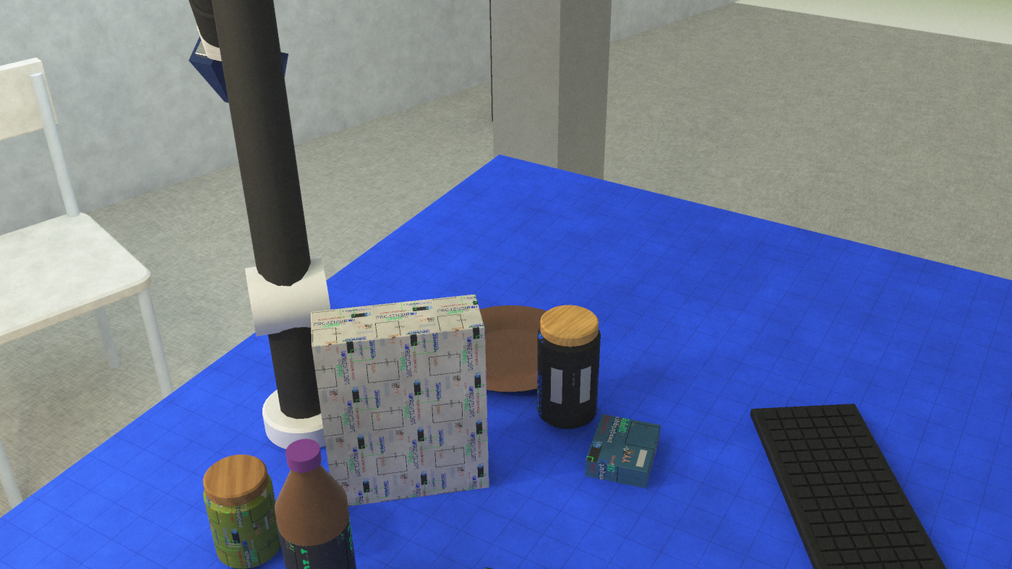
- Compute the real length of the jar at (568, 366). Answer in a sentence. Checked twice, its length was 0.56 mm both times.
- About 150 mm, going by the photo. Is 0.56 mm a typo?
